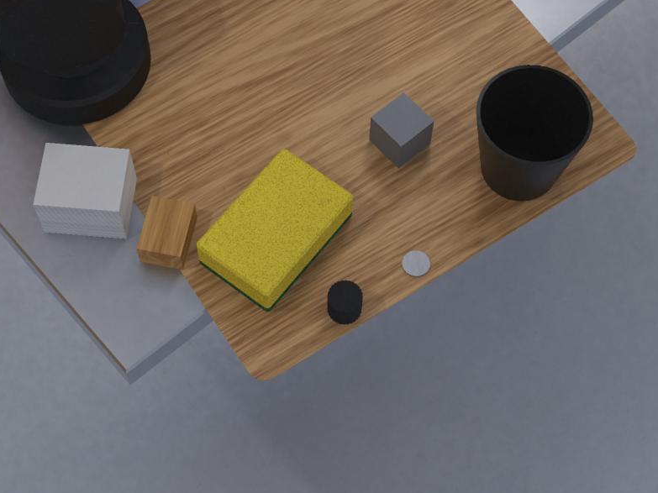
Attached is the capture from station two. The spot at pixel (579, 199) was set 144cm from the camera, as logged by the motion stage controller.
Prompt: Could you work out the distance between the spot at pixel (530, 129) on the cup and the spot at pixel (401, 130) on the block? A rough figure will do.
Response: 9cm

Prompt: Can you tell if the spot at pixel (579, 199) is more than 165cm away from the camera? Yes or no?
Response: No

